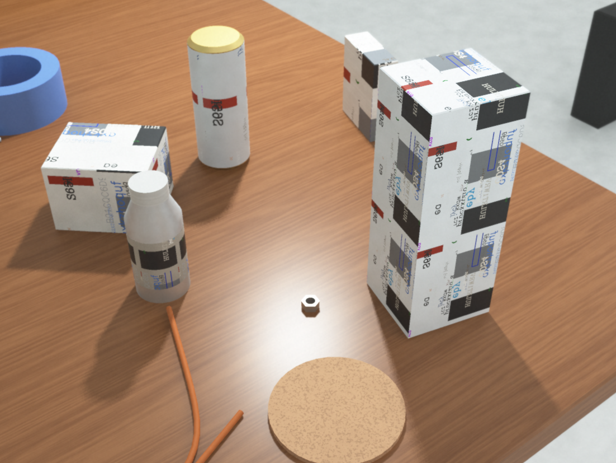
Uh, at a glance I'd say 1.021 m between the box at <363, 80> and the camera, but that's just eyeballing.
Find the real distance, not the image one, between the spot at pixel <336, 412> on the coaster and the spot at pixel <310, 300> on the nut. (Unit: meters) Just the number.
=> 0.118
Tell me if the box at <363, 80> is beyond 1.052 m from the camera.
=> no
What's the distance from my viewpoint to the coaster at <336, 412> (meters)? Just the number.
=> 0.574
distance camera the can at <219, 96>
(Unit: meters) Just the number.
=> 0.765
